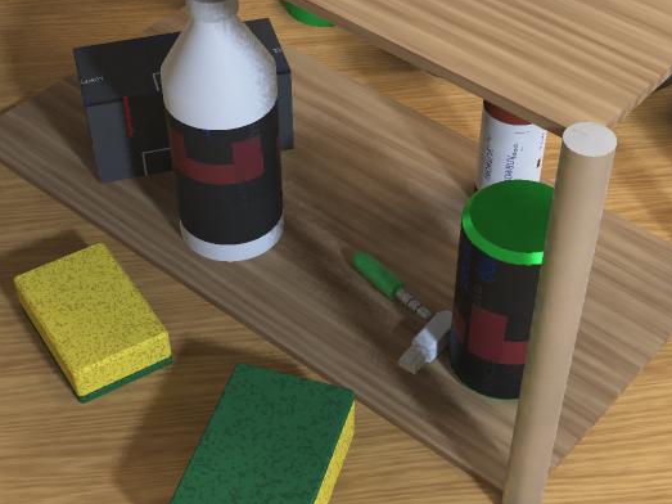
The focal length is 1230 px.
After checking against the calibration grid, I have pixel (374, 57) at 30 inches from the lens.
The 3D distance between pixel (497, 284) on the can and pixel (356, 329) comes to 4 inches.
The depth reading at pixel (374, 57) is 30 inches.
